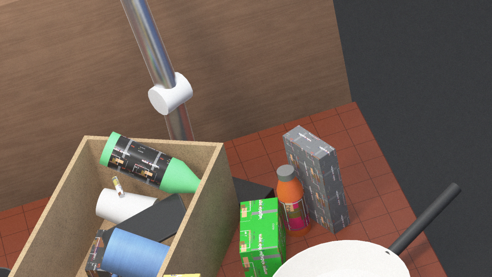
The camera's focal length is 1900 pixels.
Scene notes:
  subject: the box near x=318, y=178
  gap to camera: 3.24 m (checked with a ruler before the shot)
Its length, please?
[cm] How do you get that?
Distance from the camera ≈ 324.0 cm (your figure)
Opposite edges: (306, 129), (328, 230)
Size in pixels = sqrt((328 - 306)^2 + (230 - 129)^2) = 103 px
True size = distance from the camera * size in pixels / focal length = 324.0 * 103 / 1900 = 17.6 cm
